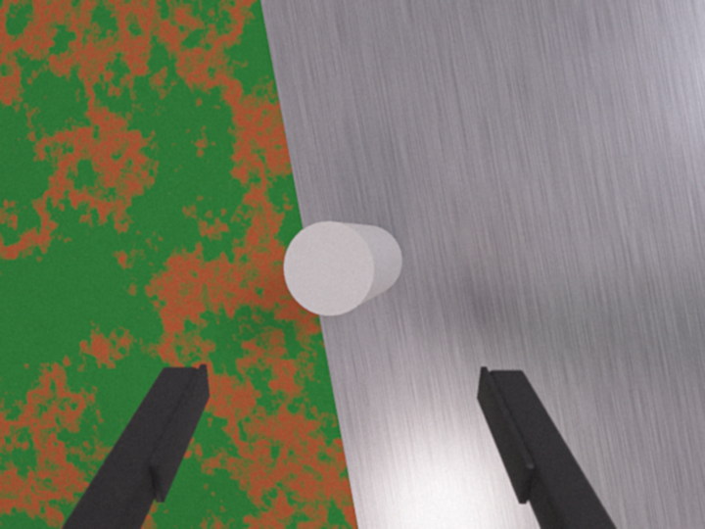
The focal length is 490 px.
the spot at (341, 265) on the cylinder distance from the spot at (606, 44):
0.16 m
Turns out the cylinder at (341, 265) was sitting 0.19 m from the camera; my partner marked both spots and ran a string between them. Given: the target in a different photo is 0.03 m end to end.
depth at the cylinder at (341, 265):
0.19 m
